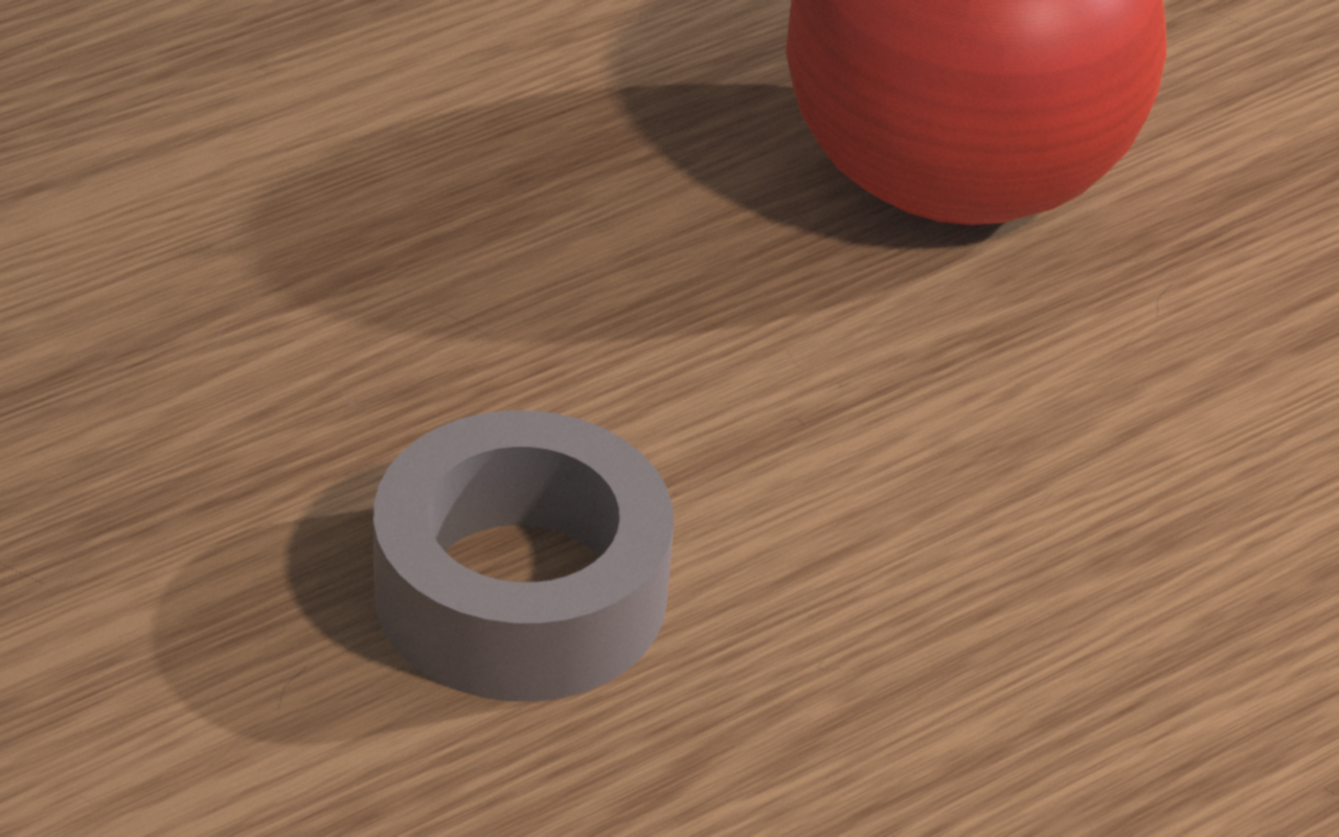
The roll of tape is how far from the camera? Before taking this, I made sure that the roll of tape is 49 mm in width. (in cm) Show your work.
Actual span ~ 4.9 cm (from the question)
Endpoints: (373, 556), (670, 556)
Span in pixels = 670 - 373 = 297 px
Focal length ~ 3240 px
Distance = focal length * actual span / span in pixels = 3240 * 4.9 / 297 = 53.5 cm
